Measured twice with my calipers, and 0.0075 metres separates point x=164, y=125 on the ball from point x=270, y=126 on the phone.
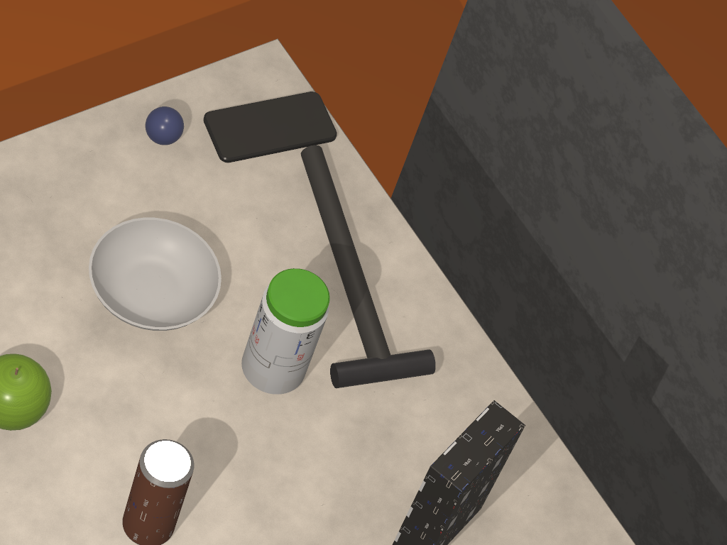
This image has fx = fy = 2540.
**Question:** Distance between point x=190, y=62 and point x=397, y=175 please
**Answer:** around 0.34 metres

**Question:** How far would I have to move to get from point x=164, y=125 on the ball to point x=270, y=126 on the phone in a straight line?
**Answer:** 0.0075 metres can't be right. It looks like about 0.13 metres.

